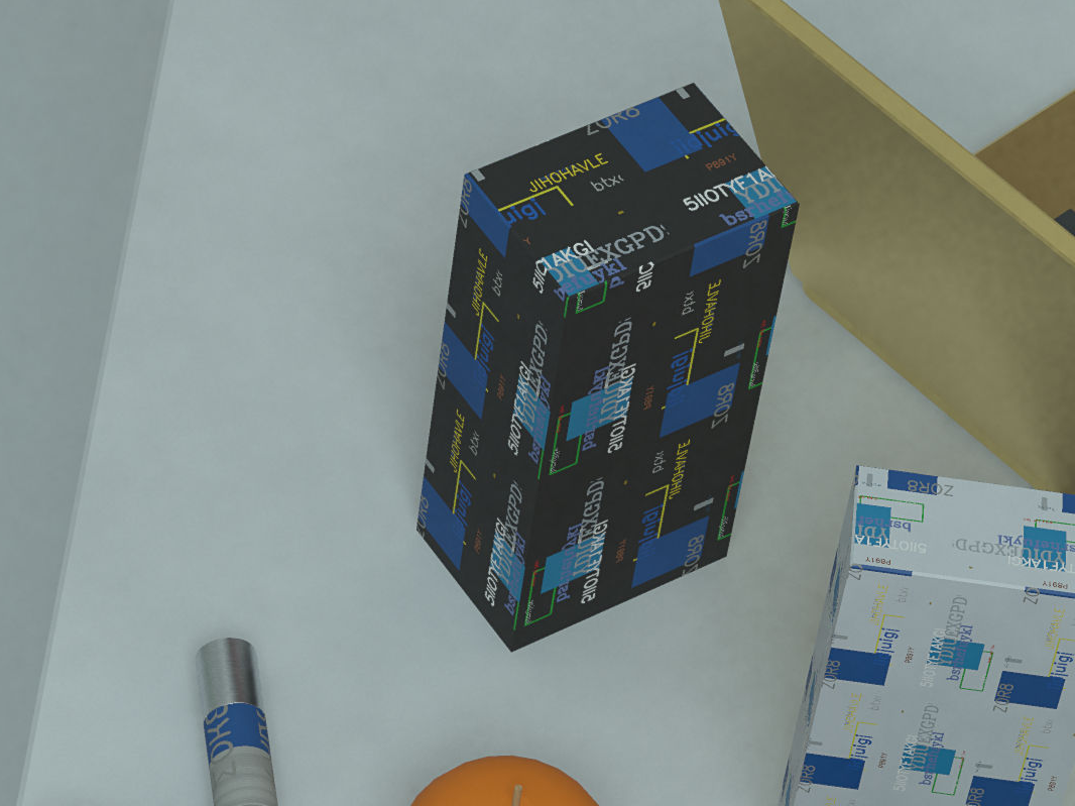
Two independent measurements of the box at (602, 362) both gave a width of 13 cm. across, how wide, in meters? 0.13
